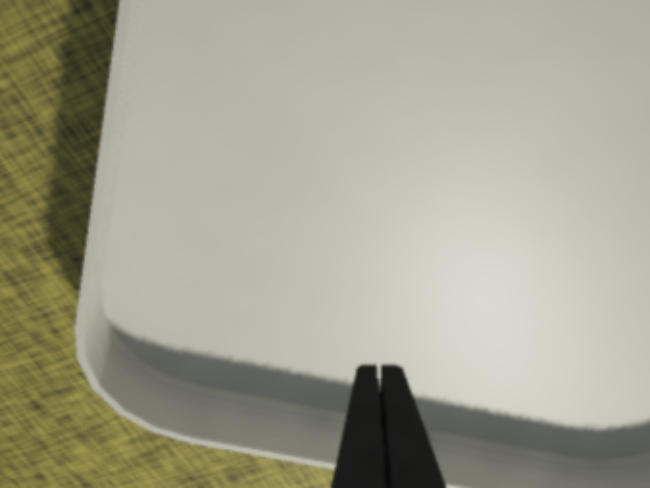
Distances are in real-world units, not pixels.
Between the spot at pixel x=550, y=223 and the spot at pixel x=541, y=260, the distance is 0.6 inches.
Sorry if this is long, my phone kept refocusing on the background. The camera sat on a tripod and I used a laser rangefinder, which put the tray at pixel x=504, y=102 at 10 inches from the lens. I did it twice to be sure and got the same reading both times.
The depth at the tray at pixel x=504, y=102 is 10 inches.
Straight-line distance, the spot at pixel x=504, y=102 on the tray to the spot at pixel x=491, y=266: 2.6 inches.
